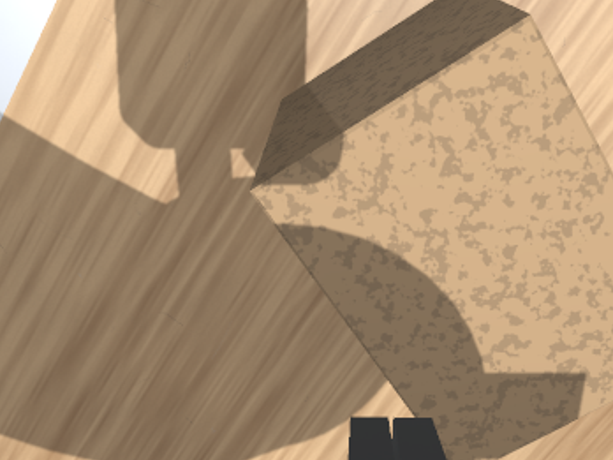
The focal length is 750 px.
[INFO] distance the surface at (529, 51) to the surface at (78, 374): 20.5 cm
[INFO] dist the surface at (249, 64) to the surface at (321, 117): 6.7 cm
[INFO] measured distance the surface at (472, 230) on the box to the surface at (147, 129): 12.7 cm
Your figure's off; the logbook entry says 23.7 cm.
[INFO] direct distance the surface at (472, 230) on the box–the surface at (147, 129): 23.7 cm
